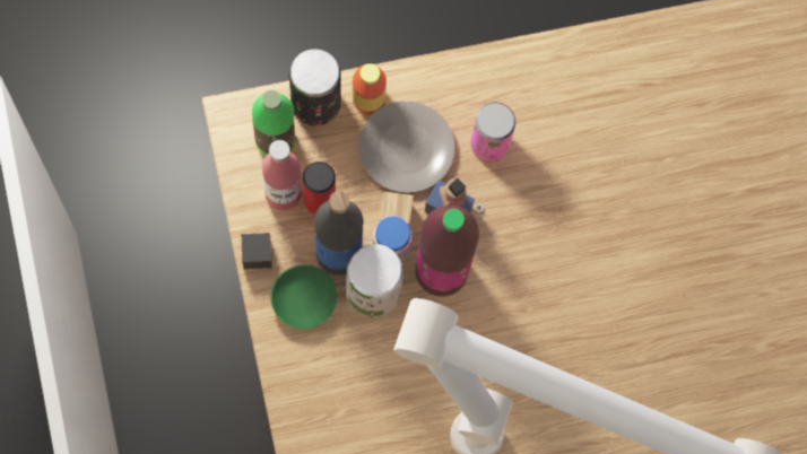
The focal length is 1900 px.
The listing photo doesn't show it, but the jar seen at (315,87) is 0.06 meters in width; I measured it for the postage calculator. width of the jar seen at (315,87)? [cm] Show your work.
Physical span = 6.0 cm, as given
There's nothing to calculate: the width is 6.0 cm.
